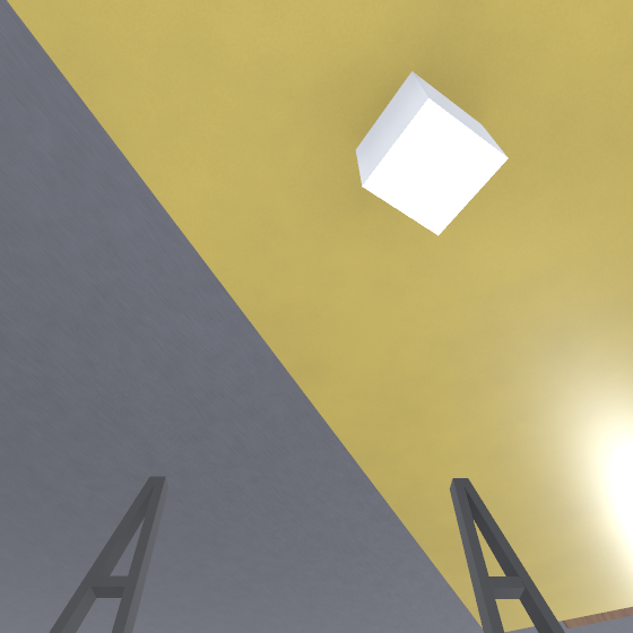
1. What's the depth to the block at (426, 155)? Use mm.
Roughly 149 millimetres.
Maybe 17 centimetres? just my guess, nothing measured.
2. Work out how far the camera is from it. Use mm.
Roughly 149 millimetres.
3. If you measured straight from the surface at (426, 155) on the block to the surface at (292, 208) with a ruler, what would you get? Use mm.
Roughly 59 millimetres.
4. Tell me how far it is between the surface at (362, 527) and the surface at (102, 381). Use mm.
Roughly 1062 millimetres.
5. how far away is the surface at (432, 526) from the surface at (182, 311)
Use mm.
Roughly 1063 millimetres.
